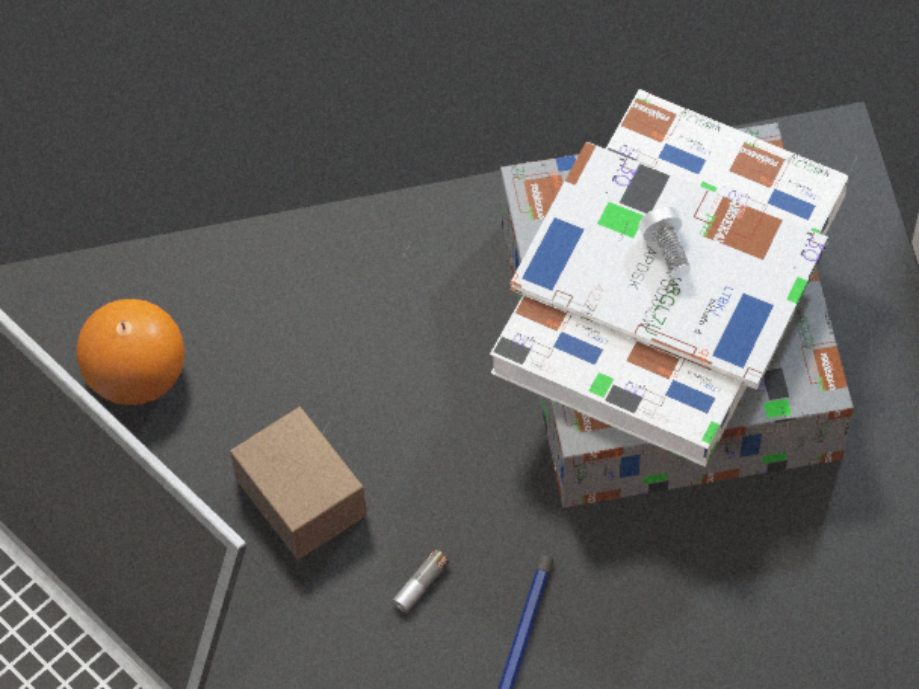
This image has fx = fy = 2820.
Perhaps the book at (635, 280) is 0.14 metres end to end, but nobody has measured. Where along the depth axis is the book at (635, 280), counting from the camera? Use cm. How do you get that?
Physical size ≈ 19.3 cm
Opposite edges: (547, 214), (792, 313)
Size in the image = √((792 − 547)² + (313 − 214)²) = 264 px
Depth = focal length × physical size / size in the image = 2820 × 19.3 / 264 = 206.2 cm
